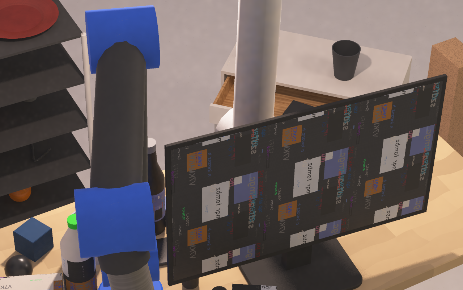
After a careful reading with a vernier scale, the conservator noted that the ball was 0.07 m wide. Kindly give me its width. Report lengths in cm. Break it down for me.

Actual size = 7.0 cm (as stated)
Answer: 7.0 cm
